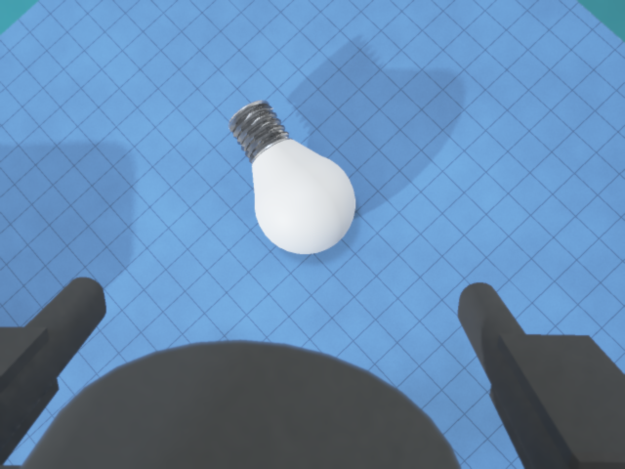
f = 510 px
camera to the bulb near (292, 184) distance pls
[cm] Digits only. 23.9
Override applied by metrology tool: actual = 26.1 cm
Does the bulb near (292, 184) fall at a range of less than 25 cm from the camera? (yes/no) no
